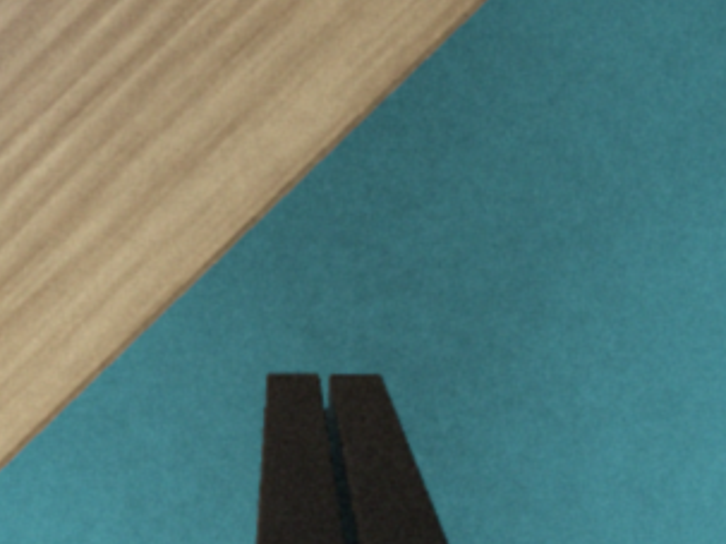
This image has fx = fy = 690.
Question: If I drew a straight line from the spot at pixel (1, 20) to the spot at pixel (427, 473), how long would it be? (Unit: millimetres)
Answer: 843

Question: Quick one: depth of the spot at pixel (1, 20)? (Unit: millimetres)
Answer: 163

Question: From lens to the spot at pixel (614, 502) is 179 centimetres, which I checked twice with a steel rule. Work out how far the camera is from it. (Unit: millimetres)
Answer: 1790

